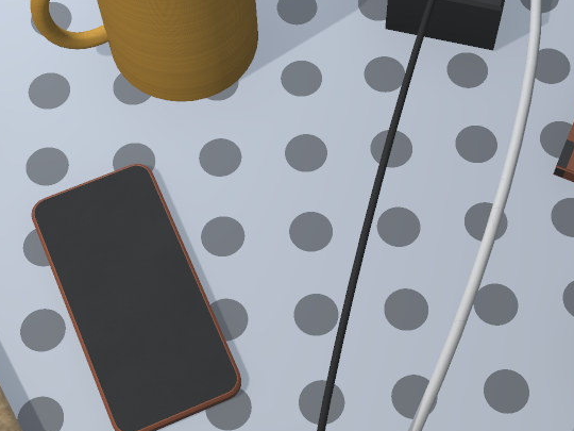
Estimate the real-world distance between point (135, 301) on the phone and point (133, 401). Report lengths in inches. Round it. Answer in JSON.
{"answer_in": 2}
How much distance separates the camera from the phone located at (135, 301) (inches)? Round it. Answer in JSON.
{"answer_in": 28}
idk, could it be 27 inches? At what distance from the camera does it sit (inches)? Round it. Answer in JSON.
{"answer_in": 28}
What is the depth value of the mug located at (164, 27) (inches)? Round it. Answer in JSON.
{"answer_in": 27}
